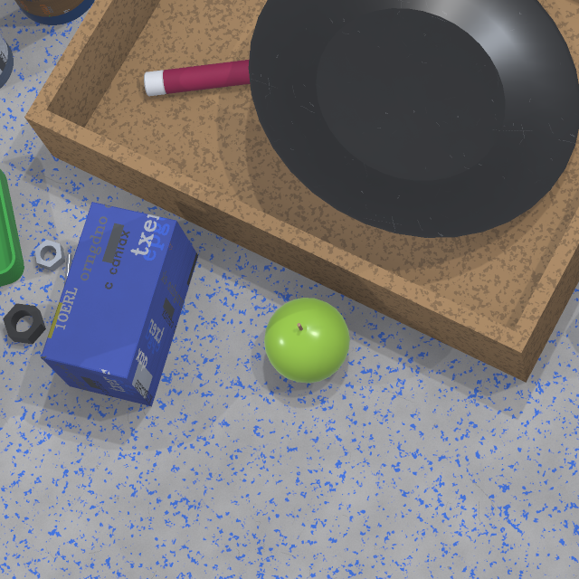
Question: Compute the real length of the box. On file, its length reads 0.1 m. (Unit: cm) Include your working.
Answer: Real size ≈ 10.0 cm (as stated)
Answer: 10.0 cm
